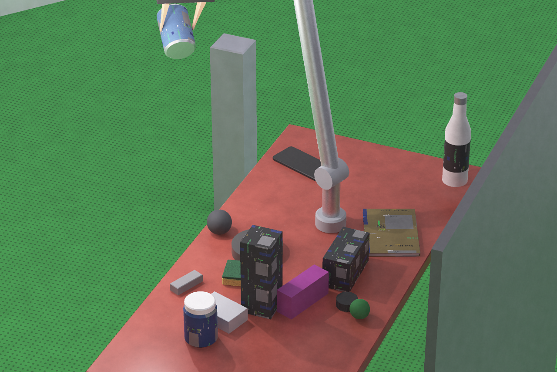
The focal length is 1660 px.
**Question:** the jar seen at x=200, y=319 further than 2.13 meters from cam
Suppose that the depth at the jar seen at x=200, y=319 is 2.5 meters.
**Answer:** yep

